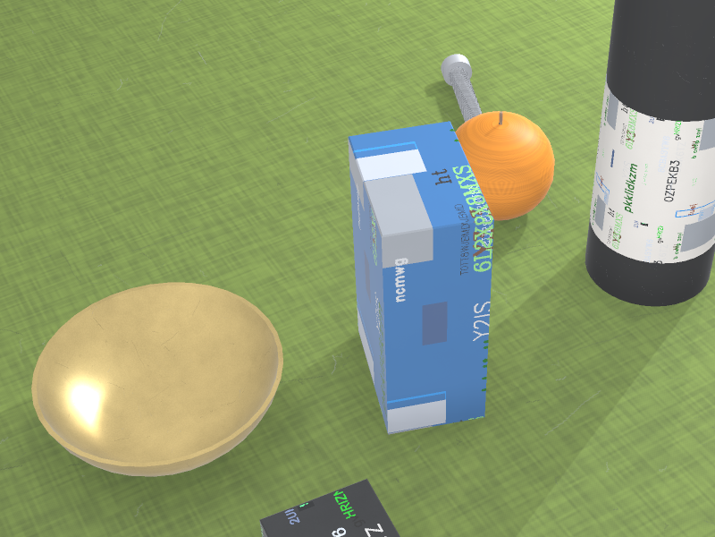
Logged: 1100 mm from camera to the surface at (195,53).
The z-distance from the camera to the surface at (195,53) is 1100 mm.
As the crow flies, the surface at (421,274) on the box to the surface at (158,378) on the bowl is 218 mm.
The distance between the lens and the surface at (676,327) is 821 mm.
